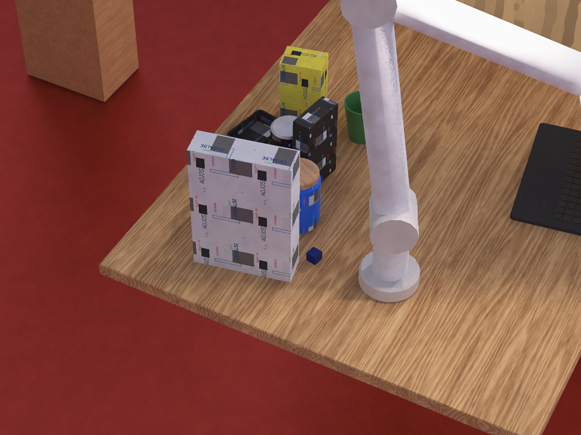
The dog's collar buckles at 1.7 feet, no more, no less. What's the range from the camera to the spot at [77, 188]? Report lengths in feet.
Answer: 13.4 feet.
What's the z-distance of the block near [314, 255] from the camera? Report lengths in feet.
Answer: 8.6 feet.
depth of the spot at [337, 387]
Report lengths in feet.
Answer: 11.7 feet.
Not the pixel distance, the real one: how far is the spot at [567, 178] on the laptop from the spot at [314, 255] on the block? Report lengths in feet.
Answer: 1.9 feet.
